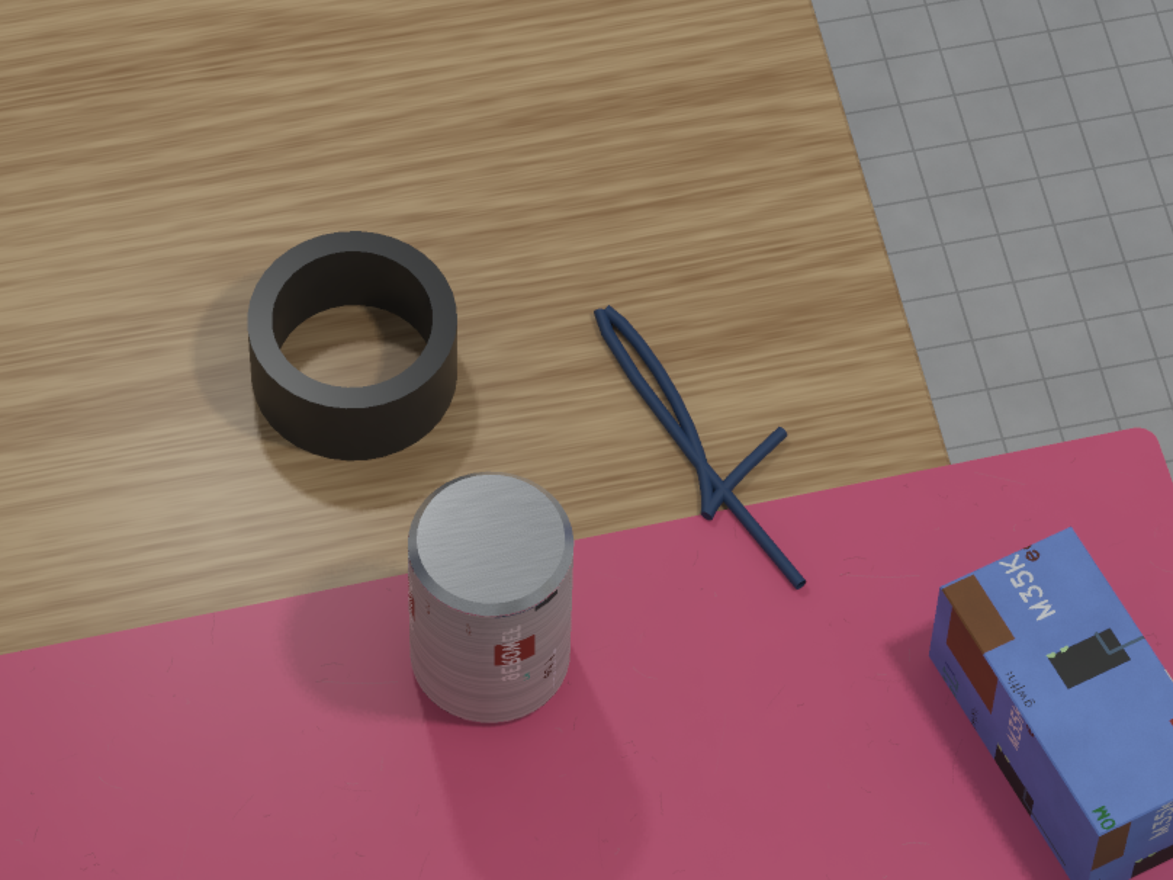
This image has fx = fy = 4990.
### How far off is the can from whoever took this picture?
About 2.2 m.

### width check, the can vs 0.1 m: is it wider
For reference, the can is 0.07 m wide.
No.

